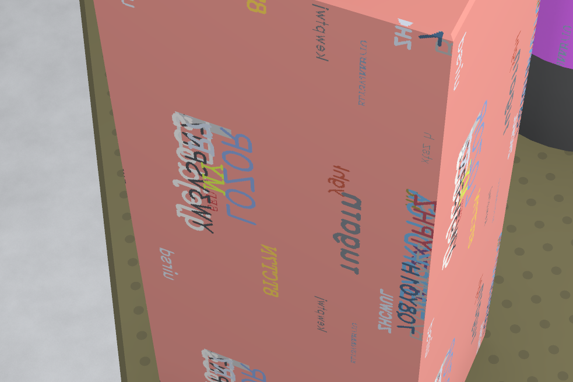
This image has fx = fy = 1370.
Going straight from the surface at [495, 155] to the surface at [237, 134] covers 7 centimetres.
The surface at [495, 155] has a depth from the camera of 33 centimetres.
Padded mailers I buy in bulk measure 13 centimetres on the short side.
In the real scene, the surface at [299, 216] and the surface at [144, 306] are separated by 15 centimetres, point to point.
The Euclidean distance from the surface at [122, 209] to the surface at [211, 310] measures 13 centimetres.
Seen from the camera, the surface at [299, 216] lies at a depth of 30 centimetres.
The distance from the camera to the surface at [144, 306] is 44 centimetres.
